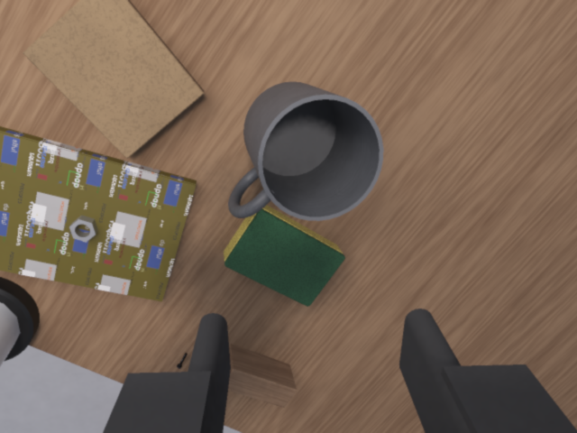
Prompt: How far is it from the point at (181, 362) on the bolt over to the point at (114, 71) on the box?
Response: My estimate is 306 mm.

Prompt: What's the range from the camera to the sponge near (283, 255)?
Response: The depth is 402 mm.

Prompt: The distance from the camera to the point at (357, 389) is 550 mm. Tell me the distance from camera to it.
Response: 550 mm from the camera.

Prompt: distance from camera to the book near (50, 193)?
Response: It's 370 mm away.

